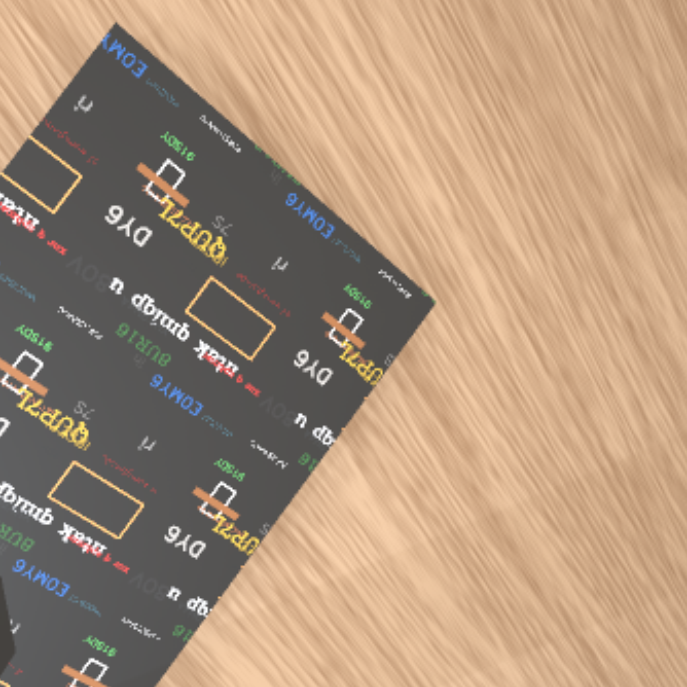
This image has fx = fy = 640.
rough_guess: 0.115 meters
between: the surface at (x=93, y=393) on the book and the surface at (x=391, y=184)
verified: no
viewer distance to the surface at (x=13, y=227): 0.233 meters
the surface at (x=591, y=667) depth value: 0.33 meters
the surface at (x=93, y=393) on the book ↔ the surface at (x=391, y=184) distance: 0.153 meters
